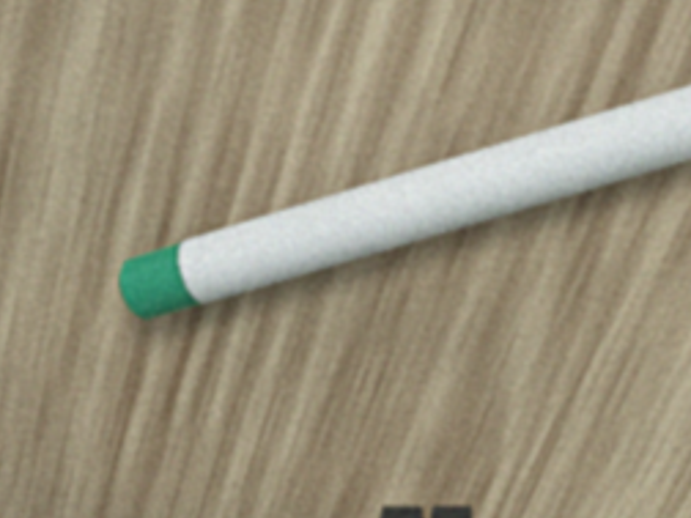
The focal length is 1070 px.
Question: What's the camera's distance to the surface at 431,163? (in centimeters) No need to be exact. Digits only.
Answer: 14

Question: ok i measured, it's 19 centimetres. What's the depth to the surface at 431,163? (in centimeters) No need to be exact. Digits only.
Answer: 19

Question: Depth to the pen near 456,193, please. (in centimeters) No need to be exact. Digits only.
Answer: 18

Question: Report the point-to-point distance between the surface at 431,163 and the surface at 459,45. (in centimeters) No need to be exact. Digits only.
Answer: 2

